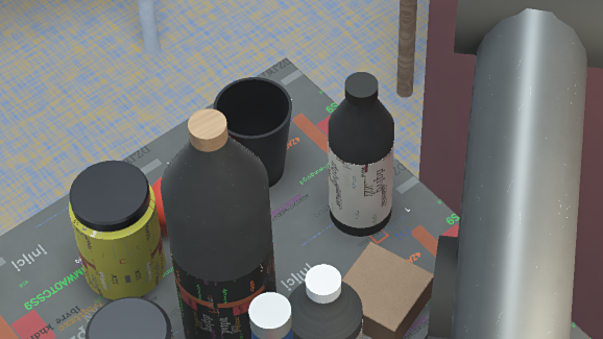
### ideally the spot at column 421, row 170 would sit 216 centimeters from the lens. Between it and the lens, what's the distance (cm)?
202 centimeters

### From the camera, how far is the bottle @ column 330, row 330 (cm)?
127 centimeters

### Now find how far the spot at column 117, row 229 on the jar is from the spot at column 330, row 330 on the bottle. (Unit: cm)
22 centimeters

